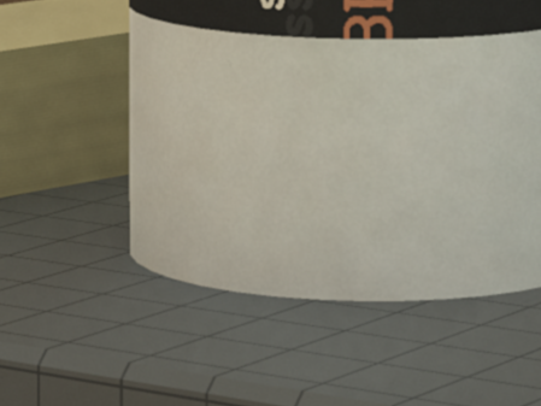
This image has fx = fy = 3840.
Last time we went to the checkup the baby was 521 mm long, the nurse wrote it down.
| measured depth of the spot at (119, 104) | 677 mm |
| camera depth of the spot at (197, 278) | 591 mm |
